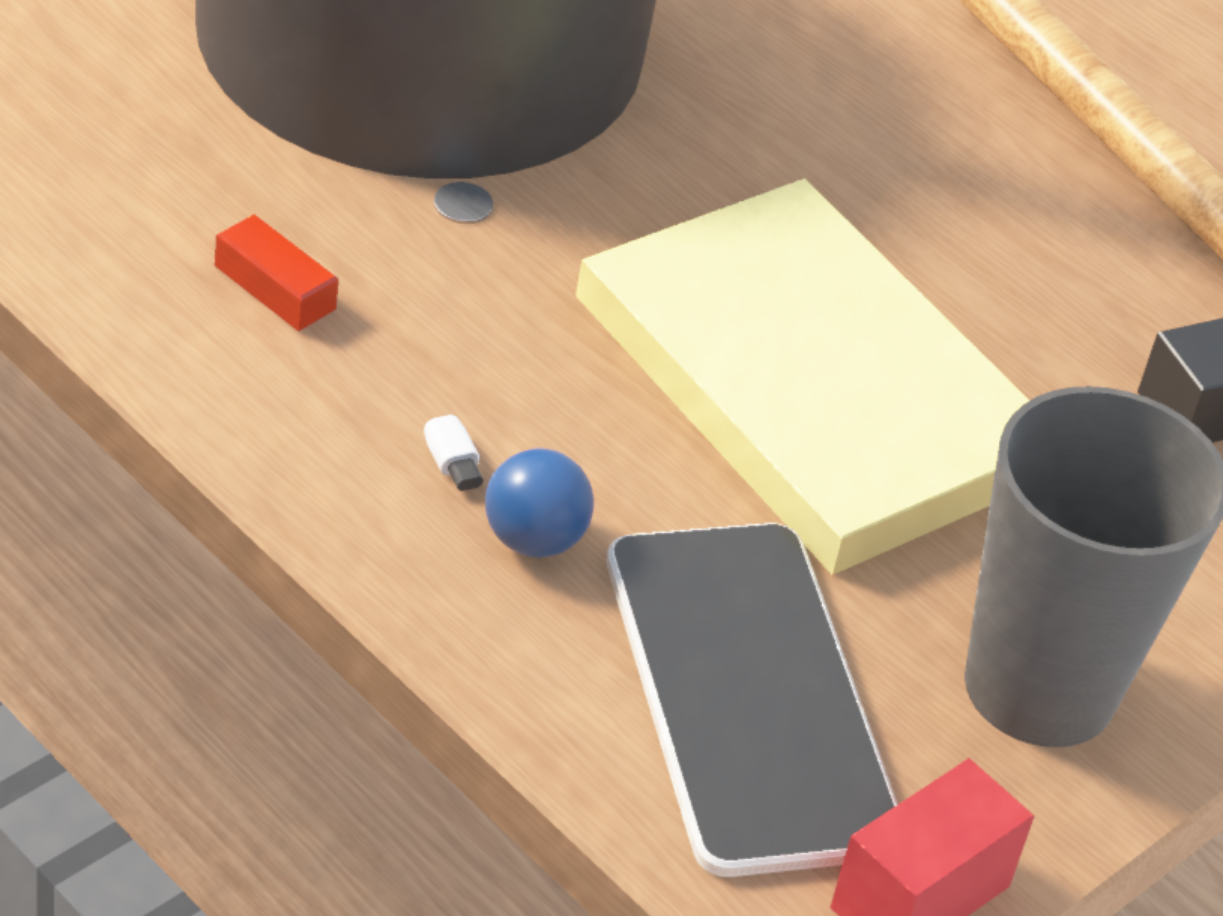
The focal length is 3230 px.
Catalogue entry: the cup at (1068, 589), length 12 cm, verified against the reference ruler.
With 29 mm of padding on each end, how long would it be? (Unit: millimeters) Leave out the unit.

178

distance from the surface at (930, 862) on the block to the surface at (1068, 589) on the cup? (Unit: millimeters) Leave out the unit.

97

